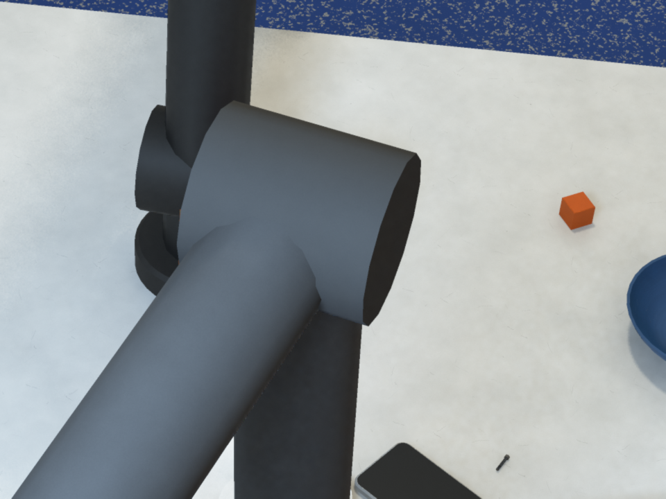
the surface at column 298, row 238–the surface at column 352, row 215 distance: 0.032 m.
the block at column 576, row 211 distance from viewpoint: 2.148 m.
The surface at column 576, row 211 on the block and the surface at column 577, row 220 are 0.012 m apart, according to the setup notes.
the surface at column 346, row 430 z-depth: 1.277 m.
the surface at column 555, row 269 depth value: 2.102 m.
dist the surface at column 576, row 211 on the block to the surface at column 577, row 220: 0.012 m.
